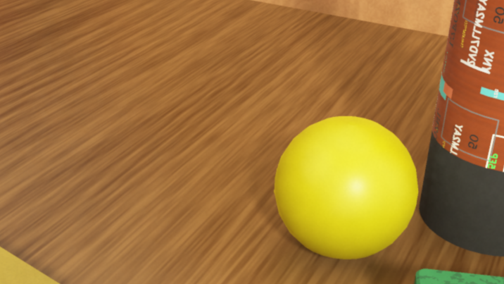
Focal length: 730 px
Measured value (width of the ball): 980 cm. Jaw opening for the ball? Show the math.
980 cm can't be right, so I'll go by the picture.
Distance from the camera ≈ 27.8 cm
Opposite edges: (274, 187), (417, 187)
Span in pixels = 417 - 274 = 143 px
Real span = distance from the camera * span in pixels / focal length = 27.8 * 143 / 730 = 5.4 cm
